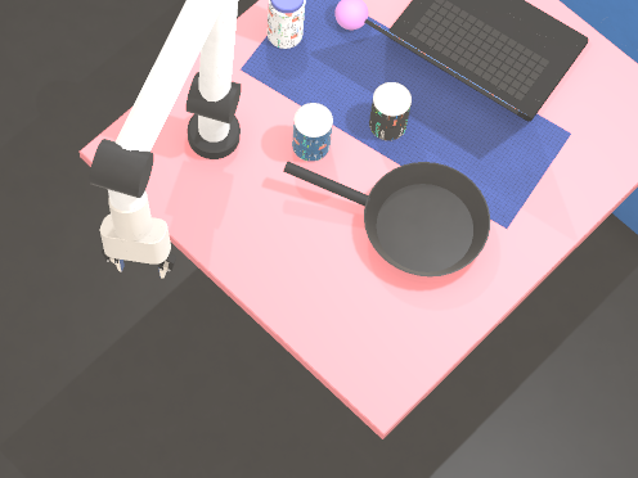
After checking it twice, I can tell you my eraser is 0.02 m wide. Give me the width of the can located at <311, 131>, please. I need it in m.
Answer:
0.07 m
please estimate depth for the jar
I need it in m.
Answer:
3.54 m
